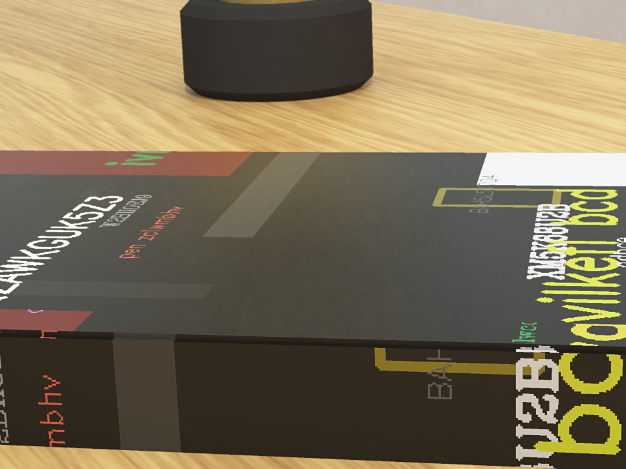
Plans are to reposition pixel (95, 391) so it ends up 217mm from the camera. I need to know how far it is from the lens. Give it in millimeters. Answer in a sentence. Pixel (95, 391) sits about 250mm away.
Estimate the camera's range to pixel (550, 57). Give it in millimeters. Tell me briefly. 627mm.
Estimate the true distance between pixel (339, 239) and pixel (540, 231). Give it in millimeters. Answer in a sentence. The distance is about 40mm.
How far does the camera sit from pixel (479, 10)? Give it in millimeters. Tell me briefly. Roughly 3211mm from the viewpoint.
